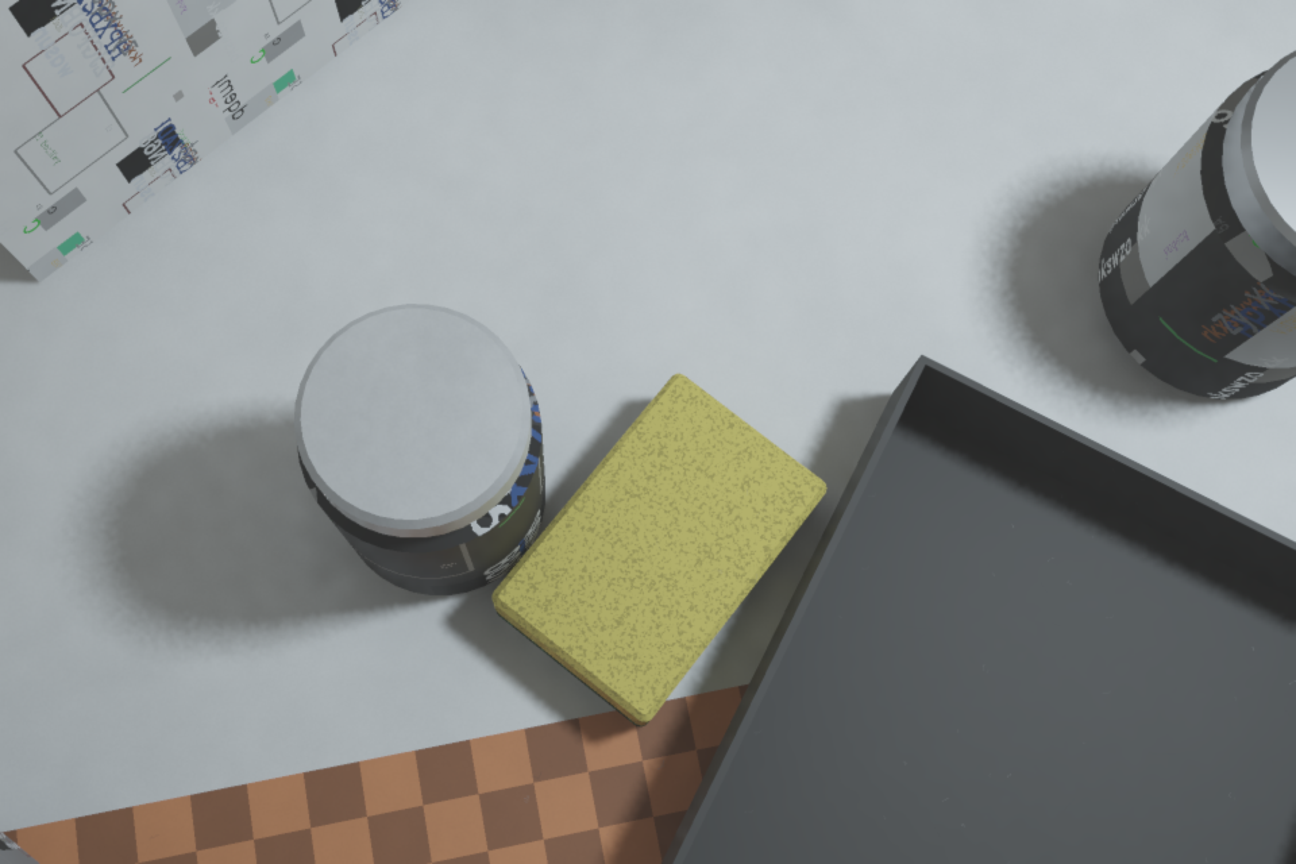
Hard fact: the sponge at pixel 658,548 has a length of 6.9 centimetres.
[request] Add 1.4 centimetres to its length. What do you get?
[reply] 8.3 centimetres
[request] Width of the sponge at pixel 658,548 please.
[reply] 4.4 centimetres
